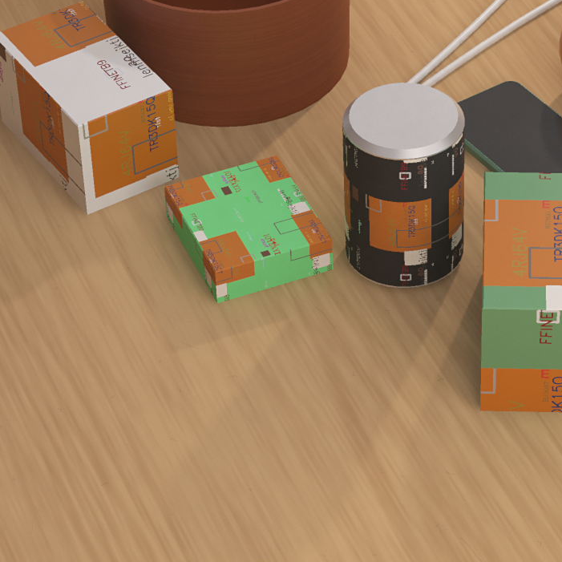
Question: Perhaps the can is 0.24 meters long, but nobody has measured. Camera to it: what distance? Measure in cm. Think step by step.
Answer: Actual size ≈ 12.7 cm
Edges: (403, 82), (403, 288)
Size in pixels = 288 − 82 = 206 px
Focal length ≈ 2620 px
Depth = focal length × actual size ÷ size in pixels = 2620 × 12.7 ÷ 206 = 161.5 cm
